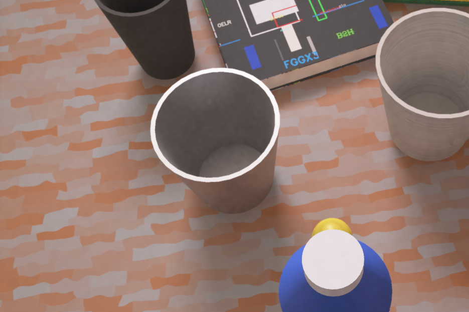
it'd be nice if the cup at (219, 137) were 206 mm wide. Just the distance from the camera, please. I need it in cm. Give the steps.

True size: about 10.1 cm
Opposite edges: (173, 85), (273, 180)
Size in pixels = sqrt((273 - 173)^2 + (180 - 85)^2) = 138 px
Focal length: about 710 px
Distance = focal length * true size / size in pixels = 710 * 10.1 / 138 = 52.0 cm
